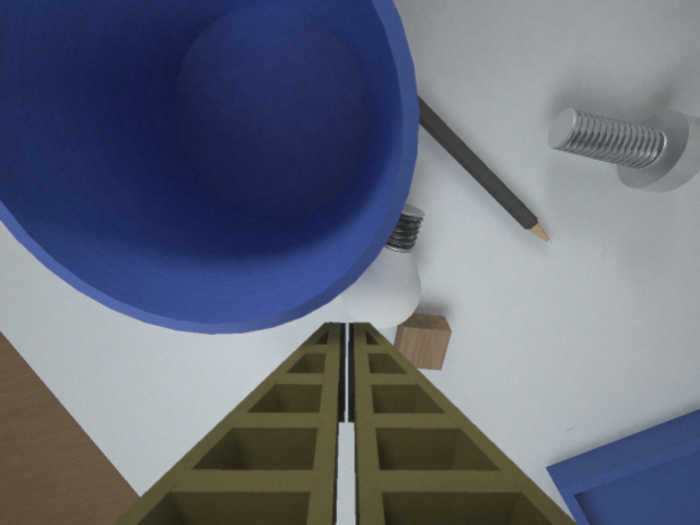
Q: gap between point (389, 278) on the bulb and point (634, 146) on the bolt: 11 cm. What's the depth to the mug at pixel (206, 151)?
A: ~15.9 cm.
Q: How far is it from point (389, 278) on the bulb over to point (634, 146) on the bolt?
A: 11 cm.
